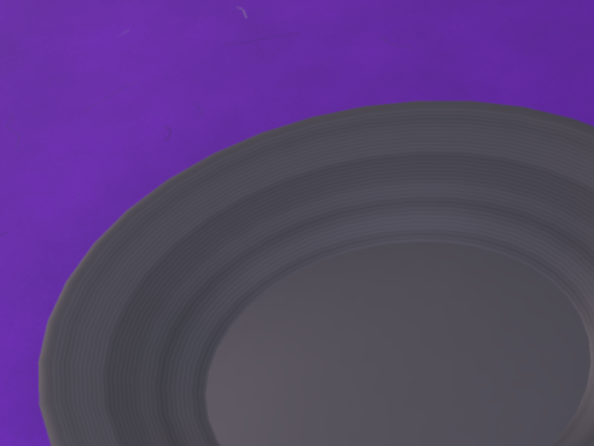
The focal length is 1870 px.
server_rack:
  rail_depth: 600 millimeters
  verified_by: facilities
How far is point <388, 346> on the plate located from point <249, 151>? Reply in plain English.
They're about 68 millimeters apart.
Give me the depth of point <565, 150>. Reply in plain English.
446 millimeters.
